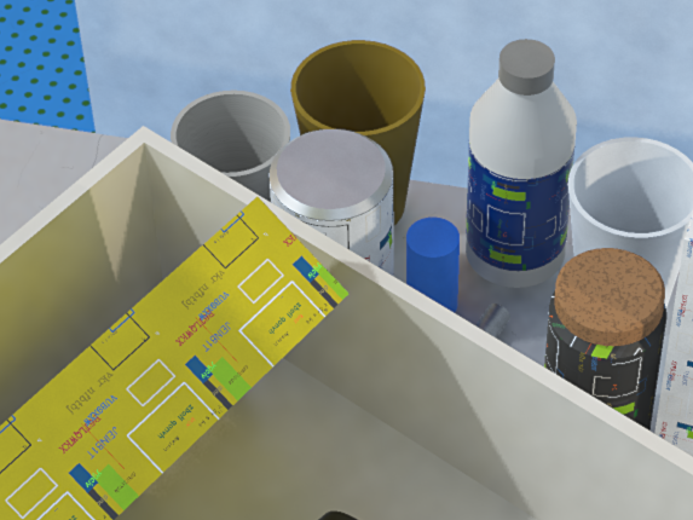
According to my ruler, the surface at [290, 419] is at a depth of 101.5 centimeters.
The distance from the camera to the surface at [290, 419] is 101.5 centimeters.
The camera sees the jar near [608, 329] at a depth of 90.4 centimeters.
